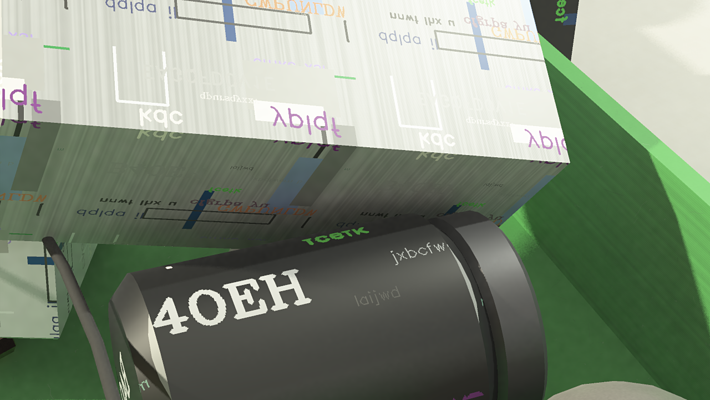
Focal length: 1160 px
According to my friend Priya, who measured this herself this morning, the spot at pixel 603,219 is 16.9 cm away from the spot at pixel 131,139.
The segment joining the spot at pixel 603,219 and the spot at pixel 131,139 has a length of 16.9 cm.
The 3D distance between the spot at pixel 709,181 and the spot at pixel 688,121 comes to 4.9 cm.
